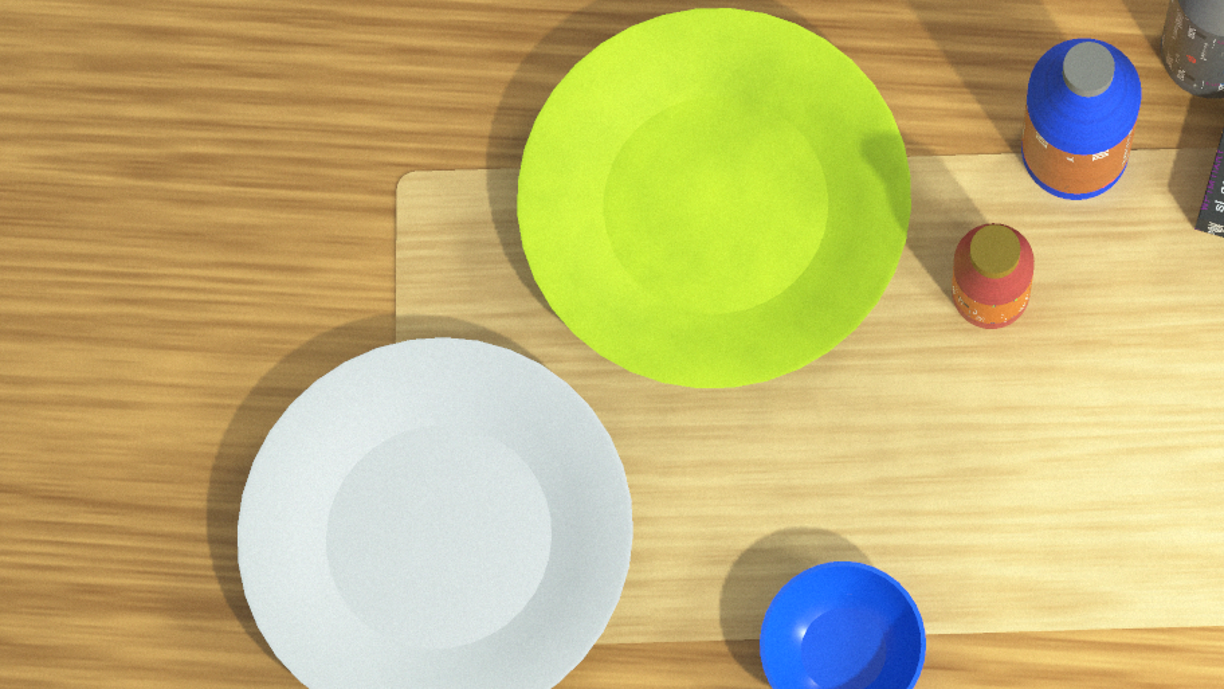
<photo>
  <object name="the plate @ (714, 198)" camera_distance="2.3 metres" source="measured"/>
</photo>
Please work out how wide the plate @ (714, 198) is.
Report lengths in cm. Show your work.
Distance ≈ 230.0 cm (given)
Edge pixels: (518, 198), (910, 198)
Size in the image = 910 - 518 = 392 px
Focal length ≈ 3710 px
Actual size = distance × size in the image / focal length = 230.0 × 392 / 3710 = 24.3 cm
